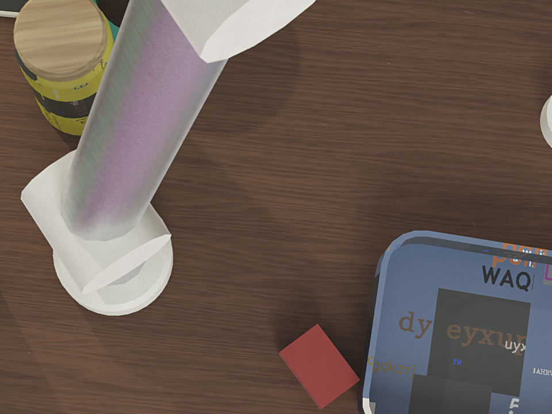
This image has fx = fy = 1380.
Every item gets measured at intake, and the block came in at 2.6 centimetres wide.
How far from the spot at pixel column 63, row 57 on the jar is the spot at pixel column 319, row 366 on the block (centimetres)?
21.2 centimetres
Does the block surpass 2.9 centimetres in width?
no
